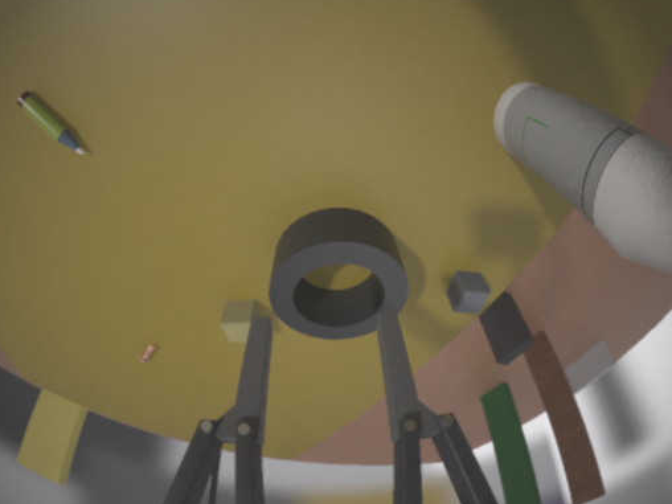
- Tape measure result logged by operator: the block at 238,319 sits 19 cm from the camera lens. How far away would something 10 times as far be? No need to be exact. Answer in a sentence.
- That would be 190 cm.
